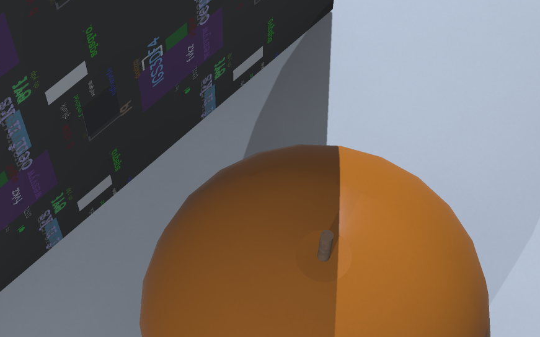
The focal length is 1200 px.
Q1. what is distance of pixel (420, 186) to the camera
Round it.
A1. 26 cm

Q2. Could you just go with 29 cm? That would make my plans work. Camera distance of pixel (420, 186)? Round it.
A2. 26 cm

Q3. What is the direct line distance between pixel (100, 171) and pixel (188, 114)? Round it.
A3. 3 cm

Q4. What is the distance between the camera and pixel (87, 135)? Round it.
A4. 29 cm

